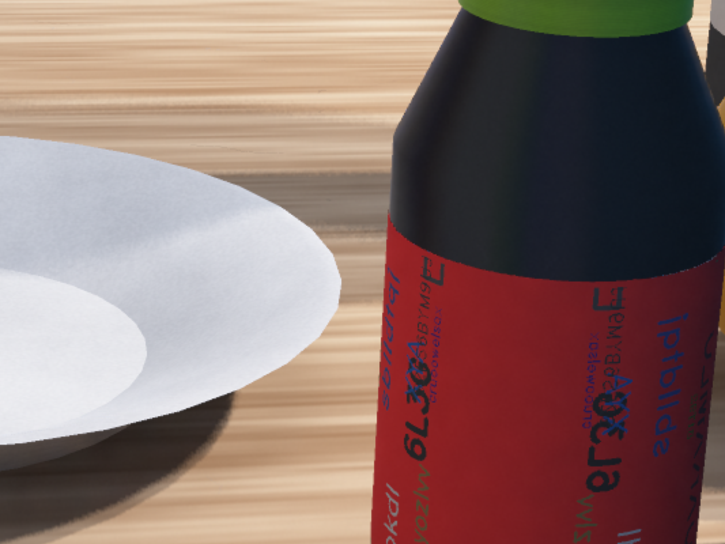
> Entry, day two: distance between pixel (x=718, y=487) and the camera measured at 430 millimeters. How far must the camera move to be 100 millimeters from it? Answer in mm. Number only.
330
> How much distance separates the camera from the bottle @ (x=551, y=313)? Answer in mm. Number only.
337
